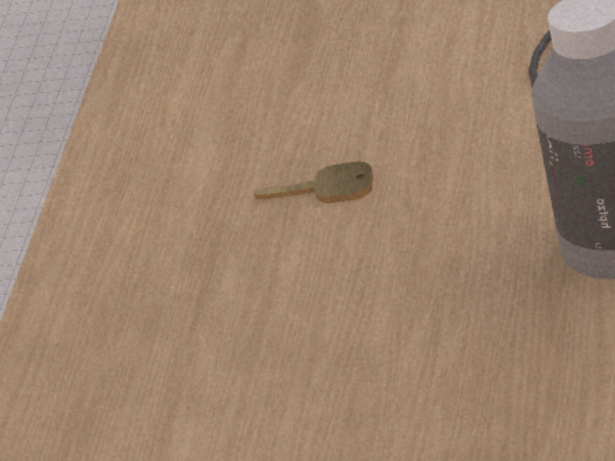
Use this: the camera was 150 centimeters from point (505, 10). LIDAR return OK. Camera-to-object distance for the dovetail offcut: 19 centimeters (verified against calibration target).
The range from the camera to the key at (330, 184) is 140 centimeters.
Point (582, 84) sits 127 centimeters from the camera.
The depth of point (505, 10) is 150 centimeters.
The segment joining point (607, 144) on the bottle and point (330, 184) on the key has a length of 16 centimeters.
